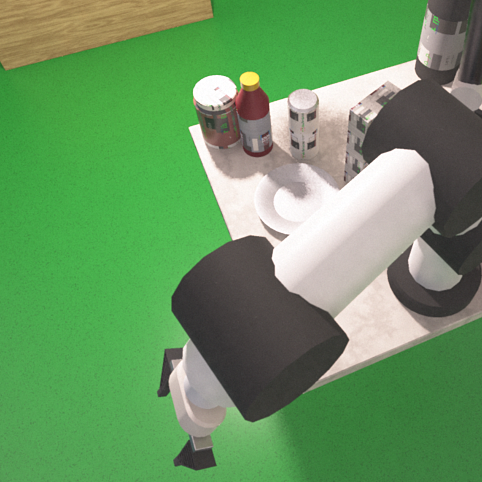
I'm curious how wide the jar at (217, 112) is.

68 millimetres

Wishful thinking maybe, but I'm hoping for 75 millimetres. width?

68 millimetres

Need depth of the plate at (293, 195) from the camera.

969 millimetres

